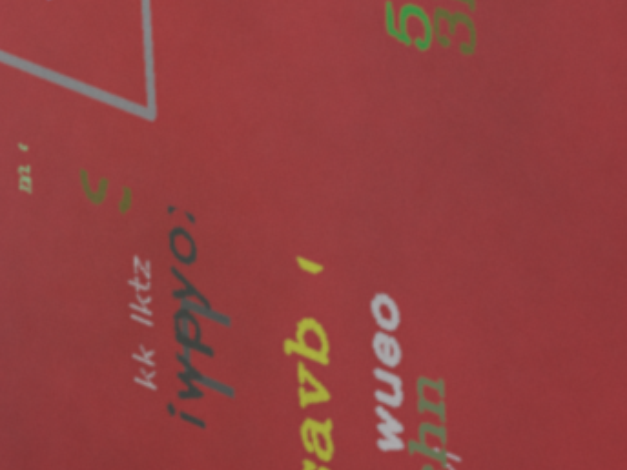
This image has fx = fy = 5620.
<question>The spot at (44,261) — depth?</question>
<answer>86.3 centimetres</answer>
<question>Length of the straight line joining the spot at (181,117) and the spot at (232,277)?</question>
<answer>2.5 centimetres</answer>
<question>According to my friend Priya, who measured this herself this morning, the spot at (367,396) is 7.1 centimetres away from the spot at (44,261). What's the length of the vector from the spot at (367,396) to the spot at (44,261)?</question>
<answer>7.1 centimetres</answer>
